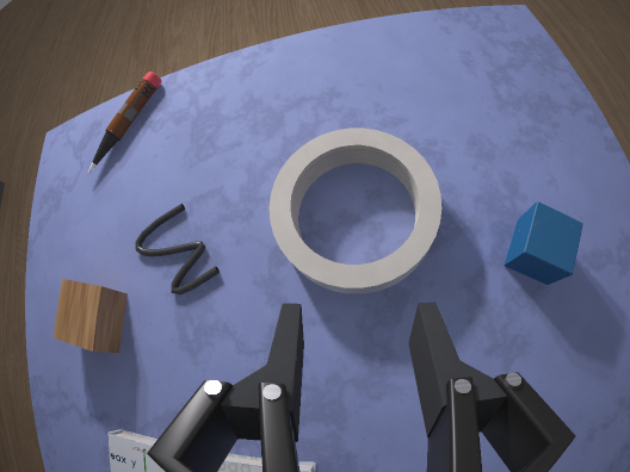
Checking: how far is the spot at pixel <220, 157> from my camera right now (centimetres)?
25.6 cm.
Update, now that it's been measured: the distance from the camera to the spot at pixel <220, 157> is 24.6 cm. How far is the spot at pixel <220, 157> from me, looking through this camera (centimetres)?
24.6 cm.
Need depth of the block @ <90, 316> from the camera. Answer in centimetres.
19.4 cm.
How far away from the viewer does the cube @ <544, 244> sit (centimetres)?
16.1 cm.
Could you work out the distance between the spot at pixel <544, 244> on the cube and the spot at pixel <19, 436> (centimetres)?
187.9 cm.
